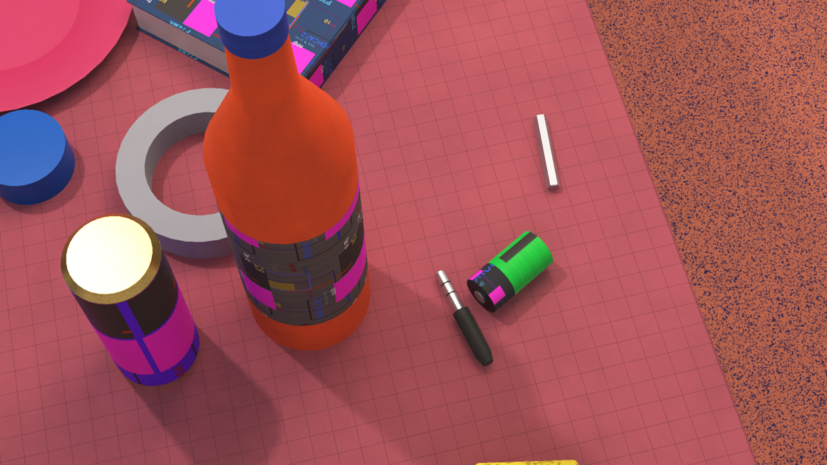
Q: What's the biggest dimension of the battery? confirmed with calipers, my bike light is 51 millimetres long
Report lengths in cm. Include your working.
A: Depth: about 80.2 cm
Opposite edges: (476, 300), (543, 242)
Span in pixels = sqrt((543 - 476)^2 + (300 - 242)^2) = 89 px
Focal length: about 1300 px
True span = depth * span in pixels / focal length = 80.2 * 89 / 1300 = 5.5 cm
